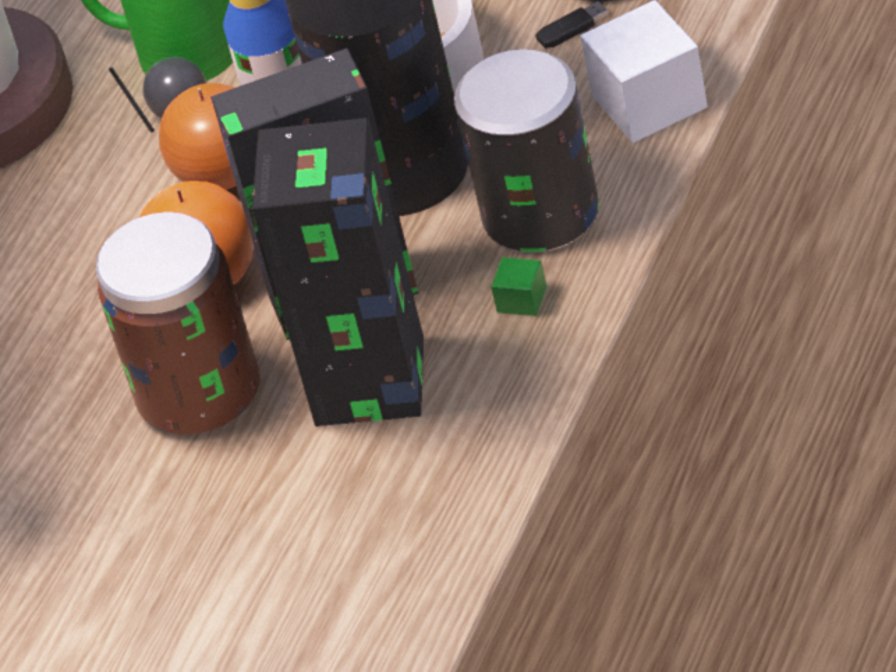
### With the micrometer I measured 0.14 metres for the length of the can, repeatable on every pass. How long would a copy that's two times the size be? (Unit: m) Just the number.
0.28

